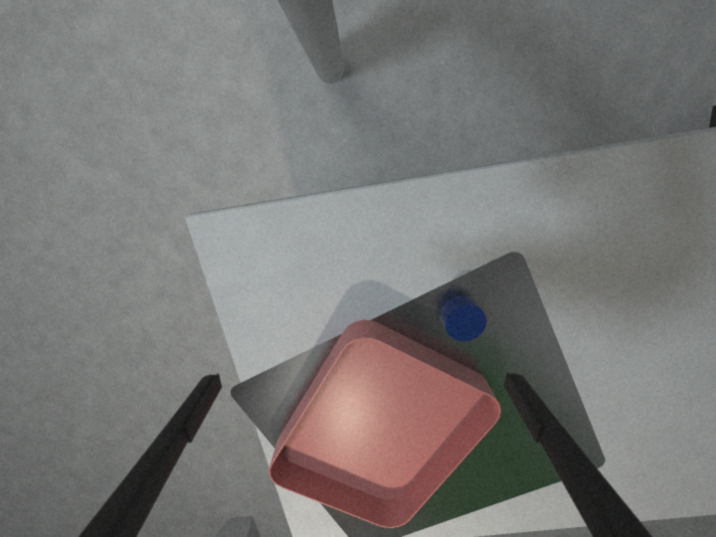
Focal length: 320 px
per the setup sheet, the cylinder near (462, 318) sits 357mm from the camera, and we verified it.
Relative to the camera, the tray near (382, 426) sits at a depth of 437mm.
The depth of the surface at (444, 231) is 350mm.
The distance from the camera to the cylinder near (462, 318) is 357mm.
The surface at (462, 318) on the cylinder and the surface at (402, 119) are 803mm apart.
